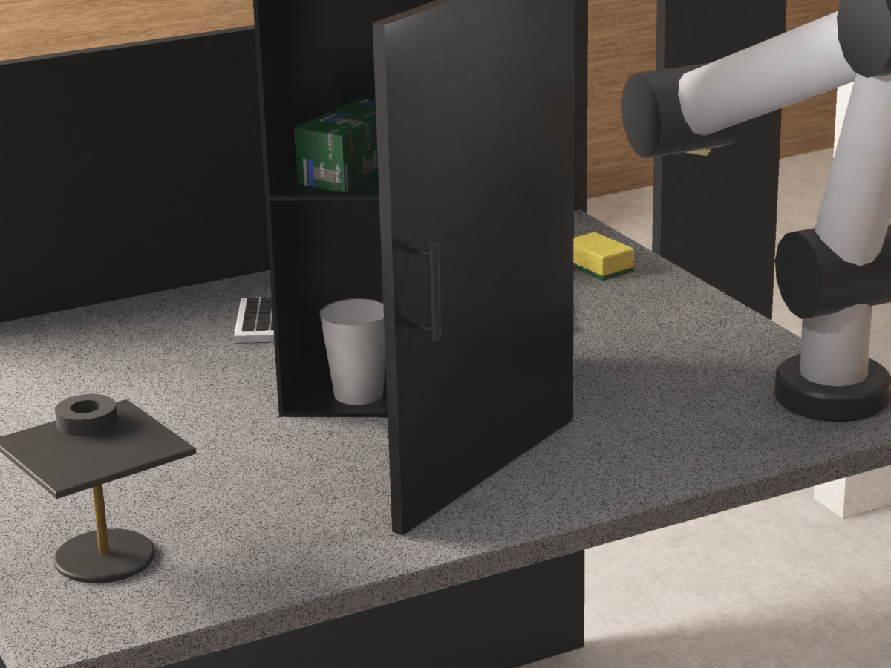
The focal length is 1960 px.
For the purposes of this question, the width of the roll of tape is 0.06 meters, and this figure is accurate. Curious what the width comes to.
0.06 meters wide.

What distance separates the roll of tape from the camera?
1.96 meters.

